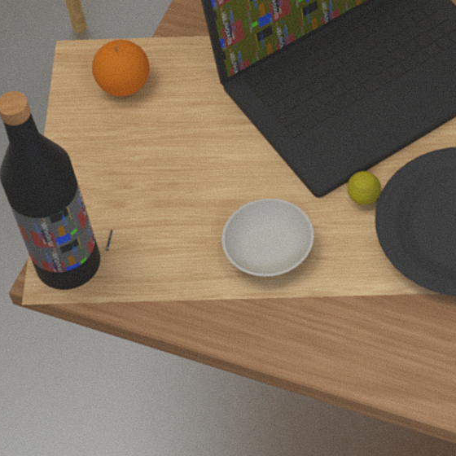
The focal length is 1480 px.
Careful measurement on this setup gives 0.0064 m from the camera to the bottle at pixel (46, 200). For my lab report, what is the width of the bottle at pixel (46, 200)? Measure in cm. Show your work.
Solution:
0.0064 m can't be right, so I'll go by the picture.
Depth ≈ 155.7 cm
Endpoints: (8, 201), (76, 178)
Apparent size = √((76 - 8)² + (201 - 178)²) = 72 px
Actual size = depth · apparent size / focal length = 155.7 · 72 / 1480 = 7.6 cm
